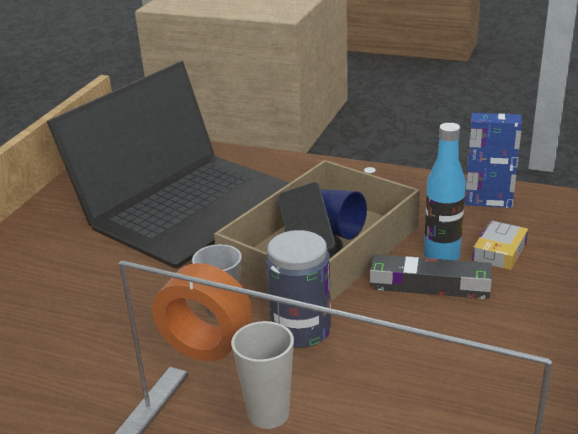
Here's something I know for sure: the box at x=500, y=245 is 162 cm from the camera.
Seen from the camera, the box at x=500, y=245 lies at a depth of 162 cm.
